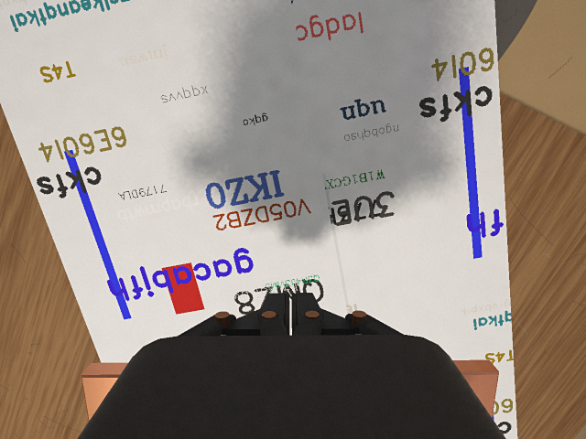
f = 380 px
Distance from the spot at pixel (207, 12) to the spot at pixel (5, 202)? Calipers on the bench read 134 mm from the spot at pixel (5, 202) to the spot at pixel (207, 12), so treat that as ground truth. 134 mm
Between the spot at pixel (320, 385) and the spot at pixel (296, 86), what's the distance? 130 mm
